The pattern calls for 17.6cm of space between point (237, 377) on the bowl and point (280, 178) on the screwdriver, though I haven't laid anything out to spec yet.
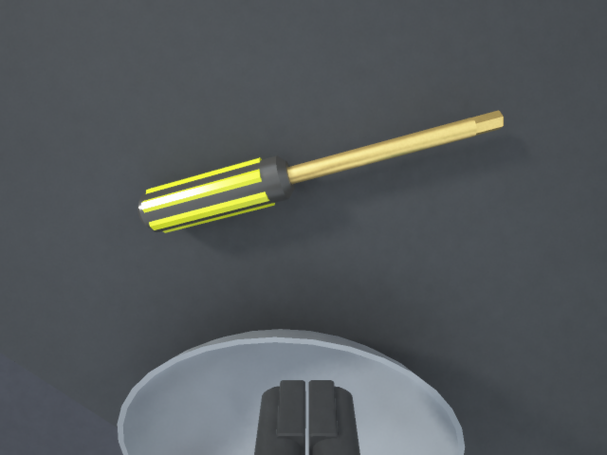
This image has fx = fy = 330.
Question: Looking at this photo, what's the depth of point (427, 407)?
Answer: 17.7cm

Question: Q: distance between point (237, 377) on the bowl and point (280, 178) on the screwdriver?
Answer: 14cm

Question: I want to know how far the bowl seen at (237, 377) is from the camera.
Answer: 20.5cm

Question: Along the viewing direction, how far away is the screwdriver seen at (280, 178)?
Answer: 12.9cm

